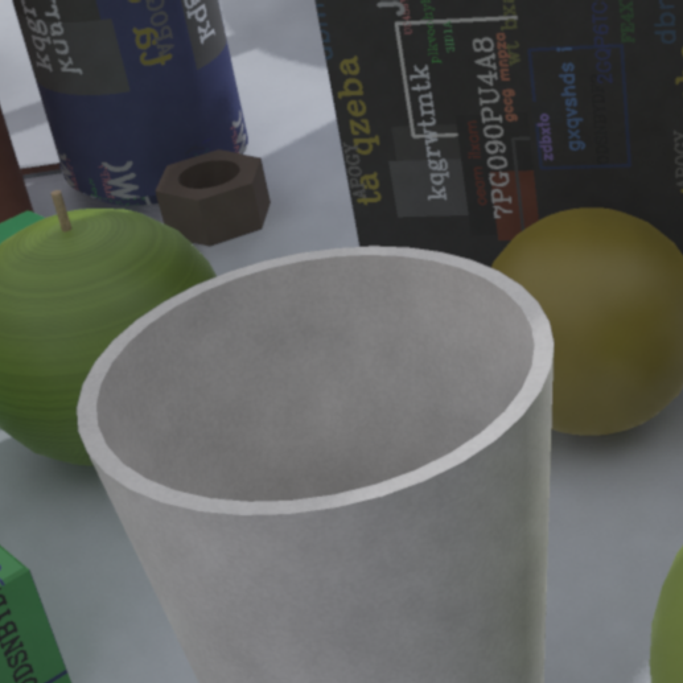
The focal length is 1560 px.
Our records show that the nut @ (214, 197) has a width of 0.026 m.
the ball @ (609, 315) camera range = 0.269 m
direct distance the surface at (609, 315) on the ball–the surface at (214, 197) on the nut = 0.138 m
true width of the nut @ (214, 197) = 0.026 m
